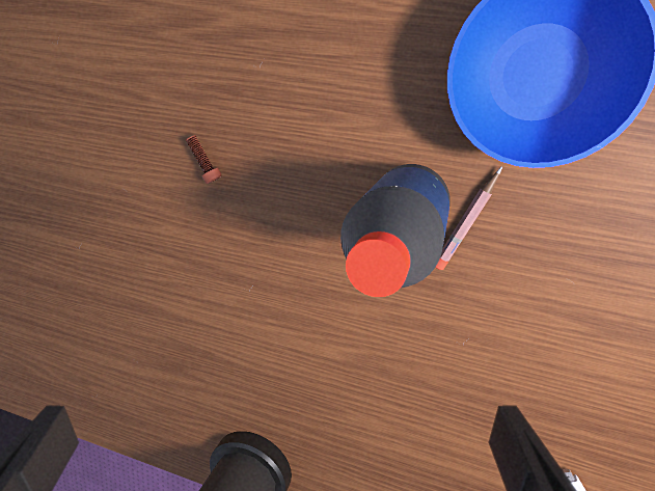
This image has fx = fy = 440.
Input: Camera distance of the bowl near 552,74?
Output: About 11.1 inches
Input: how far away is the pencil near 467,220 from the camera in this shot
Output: About 12.7 inches
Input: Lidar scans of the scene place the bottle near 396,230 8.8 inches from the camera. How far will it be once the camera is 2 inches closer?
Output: 6.8 inches
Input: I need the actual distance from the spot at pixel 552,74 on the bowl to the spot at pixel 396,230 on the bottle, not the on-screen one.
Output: About 6.3 inches
